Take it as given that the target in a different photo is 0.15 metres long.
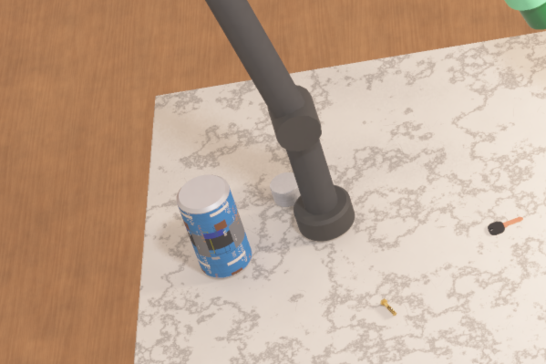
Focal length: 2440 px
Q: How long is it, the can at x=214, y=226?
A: 0.13 metres
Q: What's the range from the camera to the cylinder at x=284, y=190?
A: 3.07 metres
